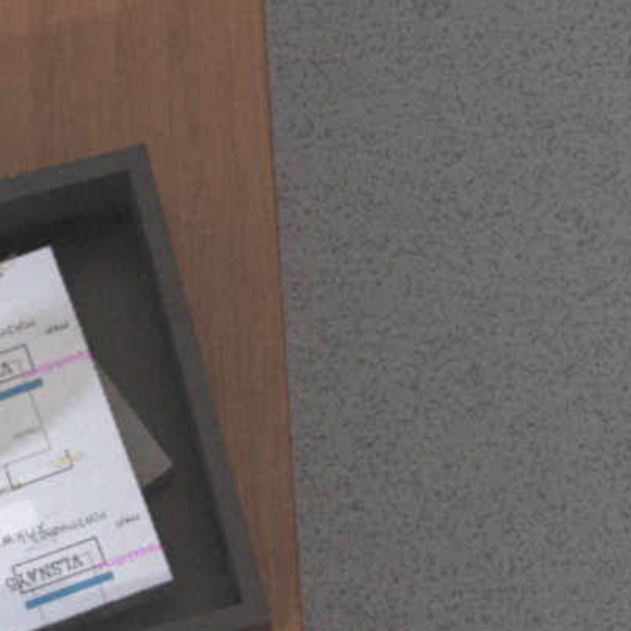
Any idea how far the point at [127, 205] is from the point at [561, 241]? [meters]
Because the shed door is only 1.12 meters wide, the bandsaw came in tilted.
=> about 0.73 meters
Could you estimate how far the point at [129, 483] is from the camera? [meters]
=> about 2.72 meters
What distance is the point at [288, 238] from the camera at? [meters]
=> about 3.44 meters
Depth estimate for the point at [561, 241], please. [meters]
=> about 3.45 meters
